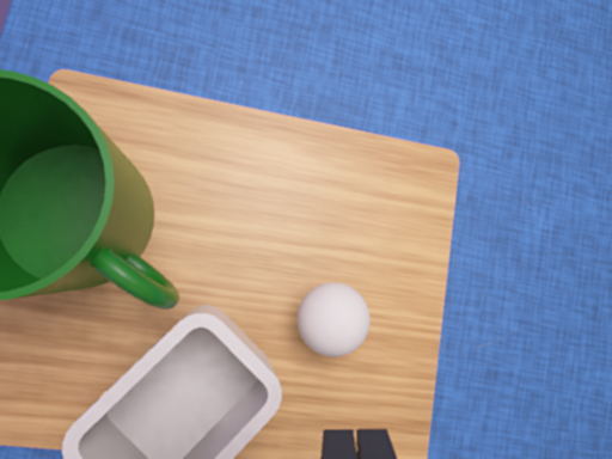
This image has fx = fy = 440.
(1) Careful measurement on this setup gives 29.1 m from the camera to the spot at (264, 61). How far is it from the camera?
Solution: About 29.1cm, going by the photo. Is 29.1 m a typo?
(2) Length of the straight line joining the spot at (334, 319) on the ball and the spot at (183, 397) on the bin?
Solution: 10.2cm or so.
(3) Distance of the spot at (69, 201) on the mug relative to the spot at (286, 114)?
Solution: 14.2cm or so.
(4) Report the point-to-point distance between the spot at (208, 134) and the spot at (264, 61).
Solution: It's about 6.3cm.
